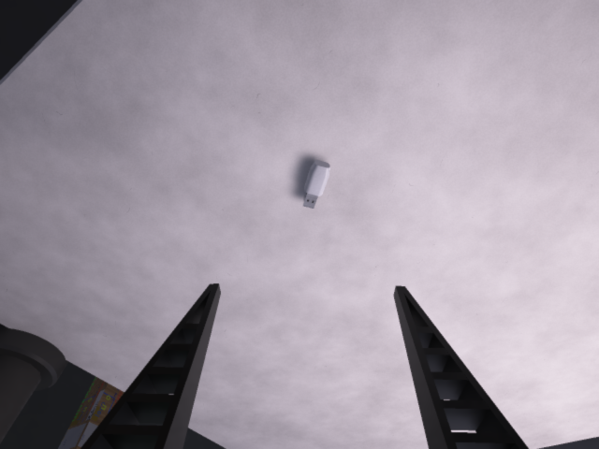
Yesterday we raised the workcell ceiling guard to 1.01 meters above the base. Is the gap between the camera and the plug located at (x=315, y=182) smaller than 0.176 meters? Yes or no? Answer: No.
